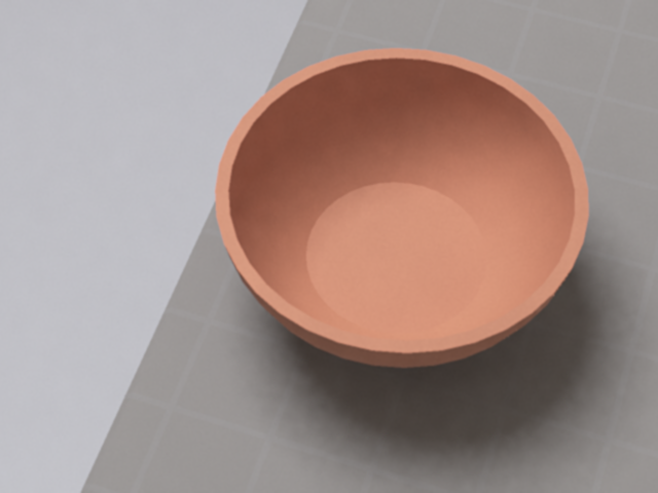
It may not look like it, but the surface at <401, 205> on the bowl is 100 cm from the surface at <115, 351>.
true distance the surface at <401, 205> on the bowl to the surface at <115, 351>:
100 cm
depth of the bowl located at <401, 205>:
34.7 cm
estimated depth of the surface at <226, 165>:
32.1 cm
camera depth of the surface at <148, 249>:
138 cm
